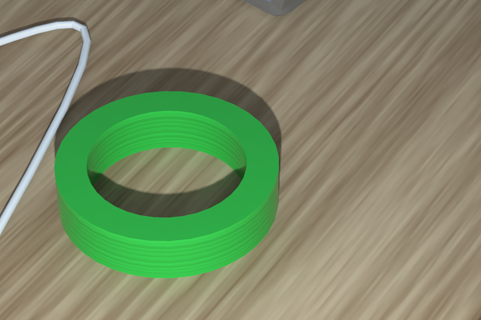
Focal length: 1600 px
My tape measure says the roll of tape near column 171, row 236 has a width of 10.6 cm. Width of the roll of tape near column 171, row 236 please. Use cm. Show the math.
Actual span ~ 10.6 cm (given)
No estimate is needed, so the answer is 10.6 cm.
